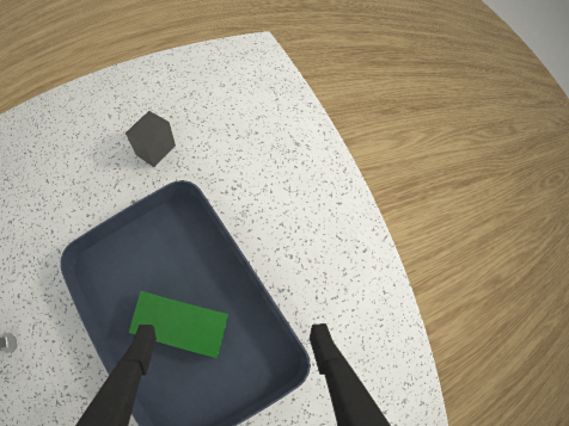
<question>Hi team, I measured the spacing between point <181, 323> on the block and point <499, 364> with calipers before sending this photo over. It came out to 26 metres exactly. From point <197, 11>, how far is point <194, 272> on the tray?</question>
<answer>~1.923 metres</answer>
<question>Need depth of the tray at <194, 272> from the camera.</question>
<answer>~0.26 metres</answer>
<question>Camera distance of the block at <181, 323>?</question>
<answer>~0.222 metres</answer>
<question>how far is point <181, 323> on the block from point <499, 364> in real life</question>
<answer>About 1.462 metres, going by the photo. Is 26 metres a typo?</answer>
